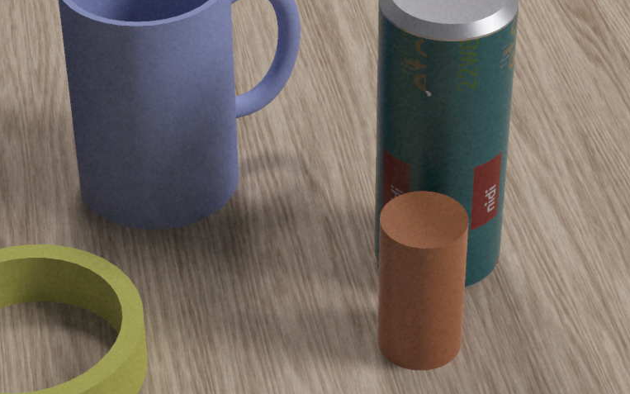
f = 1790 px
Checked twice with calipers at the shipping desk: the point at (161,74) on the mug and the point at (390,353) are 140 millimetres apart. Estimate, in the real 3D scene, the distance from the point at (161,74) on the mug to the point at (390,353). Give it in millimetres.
It comes to 140 millimetres.
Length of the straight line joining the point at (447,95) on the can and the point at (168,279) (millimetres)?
Straight line: 148 millimetres.
